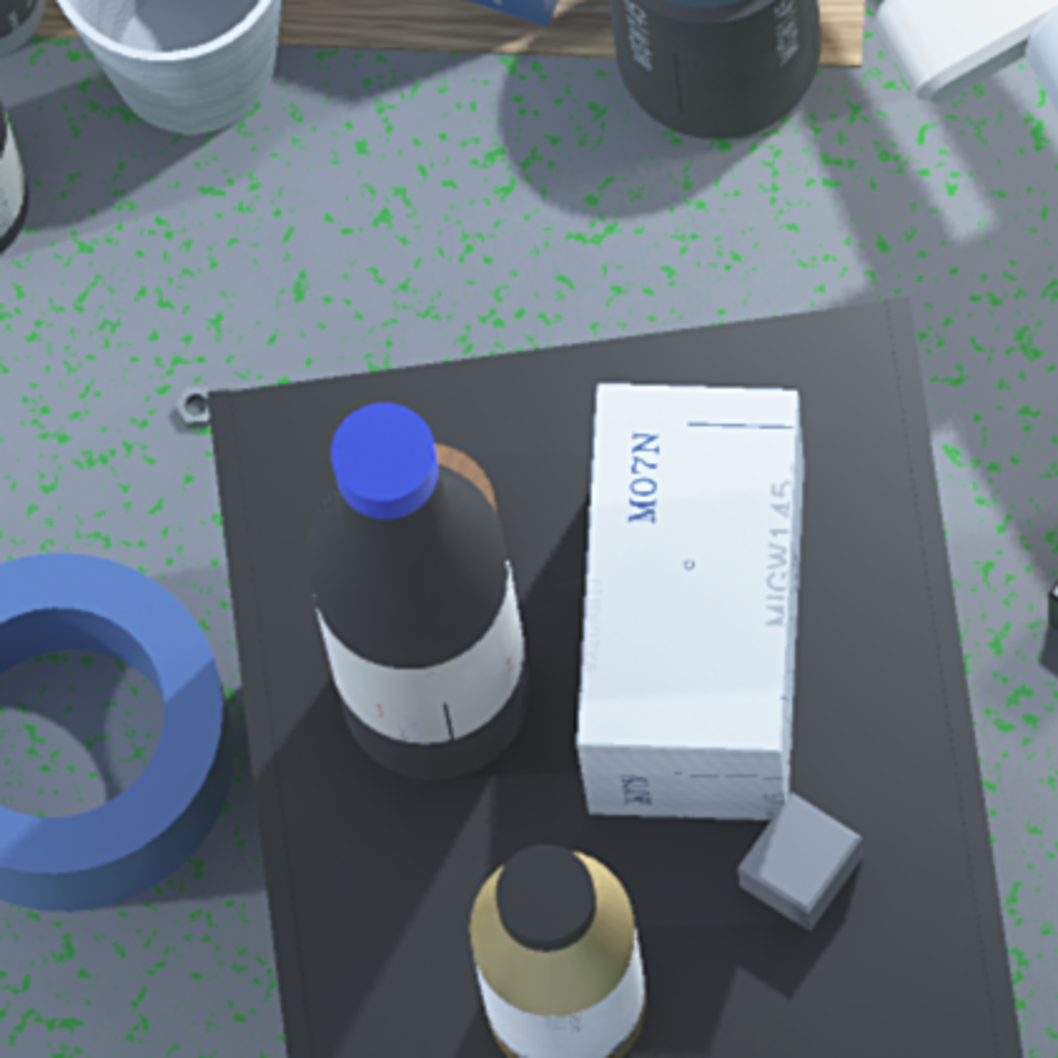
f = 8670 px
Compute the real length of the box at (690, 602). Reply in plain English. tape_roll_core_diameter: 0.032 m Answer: The true length of the box at (690, 602), not its pixel size, is 0.13 m.
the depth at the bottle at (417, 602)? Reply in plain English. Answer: The distance from the camera to the bottle at (417, 602) is 2.6 m.
